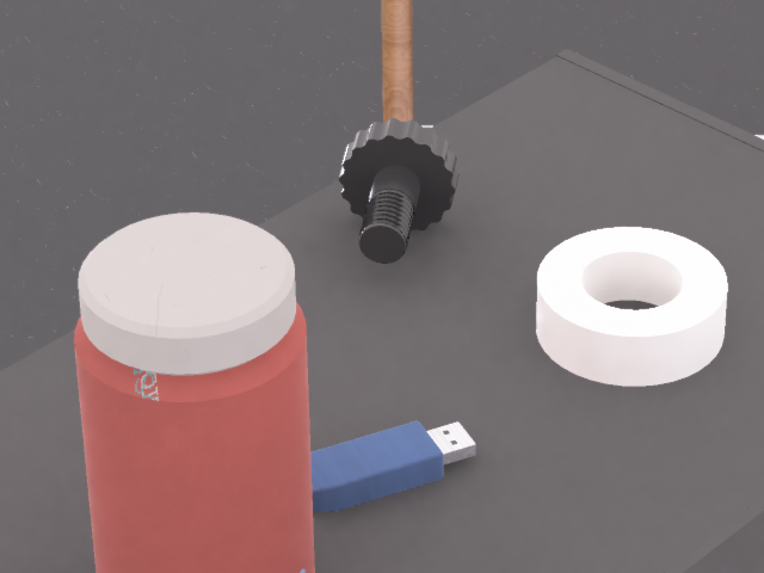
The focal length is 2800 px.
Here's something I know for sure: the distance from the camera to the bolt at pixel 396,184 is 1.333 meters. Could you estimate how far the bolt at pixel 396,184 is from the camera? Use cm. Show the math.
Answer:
Depth = 133.3 cm (given)
Answer: 133.3 cm
